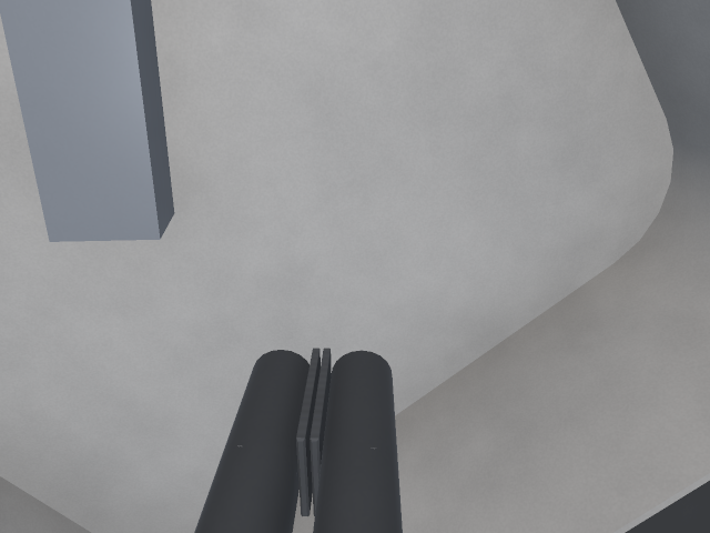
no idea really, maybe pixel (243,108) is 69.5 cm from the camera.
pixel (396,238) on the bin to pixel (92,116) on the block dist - 10 cm.
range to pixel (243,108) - 15.8 cm.
